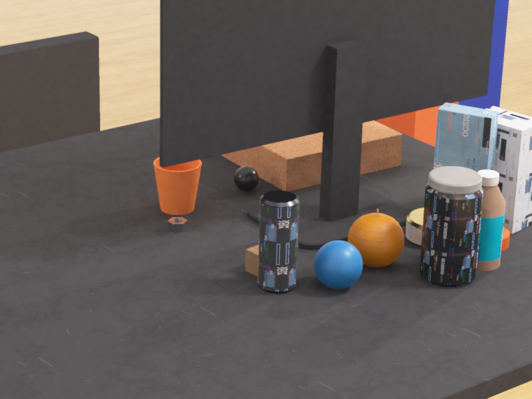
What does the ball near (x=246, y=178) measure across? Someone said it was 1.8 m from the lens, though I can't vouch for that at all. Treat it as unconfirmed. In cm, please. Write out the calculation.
Depth ≈ 241.8 cm
Edges: (234, 178), (258, 178)
Span in the image = 258 − 234 = 24 px
Focal length ≈ 1540 px
Physical span = depth × span in the image ÷ focal length = 241.8 × 24 ÷ 1540 = 3.8 cm
